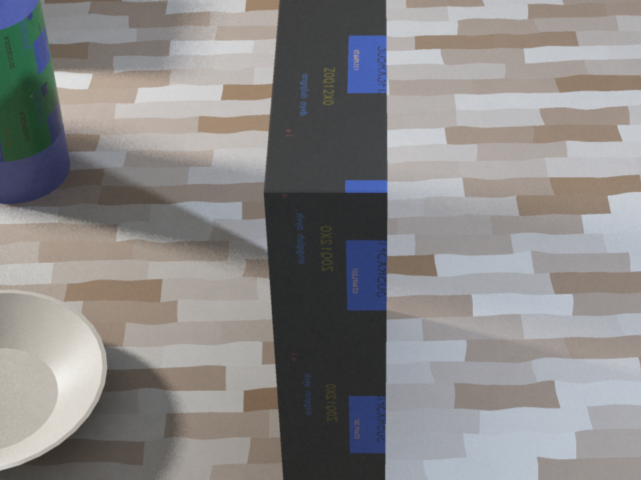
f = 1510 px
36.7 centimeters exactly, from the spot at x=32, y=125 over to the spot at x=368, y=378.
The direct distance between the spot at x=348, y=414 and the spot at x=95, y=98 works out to 44.8 centimeters.
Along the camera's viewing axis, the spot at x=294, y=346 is 69.9 centimeters out.
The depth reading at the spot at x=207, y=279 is 96 centimeters.
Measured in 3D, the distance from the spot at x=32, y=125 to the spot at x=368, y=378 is 36.7 centimeters.
